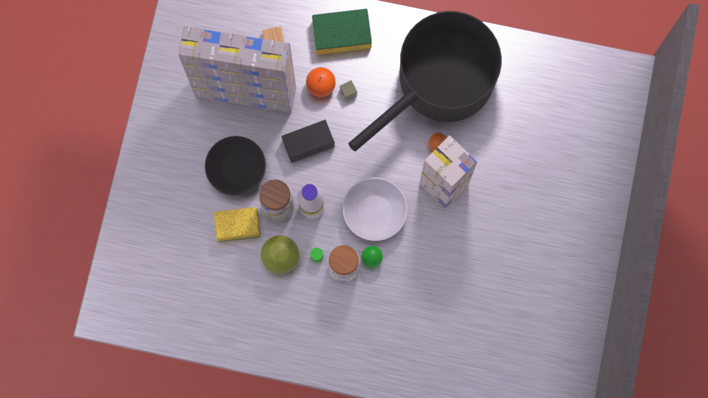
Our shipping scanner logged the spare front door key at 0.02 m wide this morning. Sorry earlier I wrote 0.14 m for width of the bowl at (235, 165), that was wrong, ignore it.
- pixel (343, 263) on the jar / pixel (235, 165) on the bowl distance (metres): 0.32
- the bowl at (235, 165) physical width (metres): 0.12
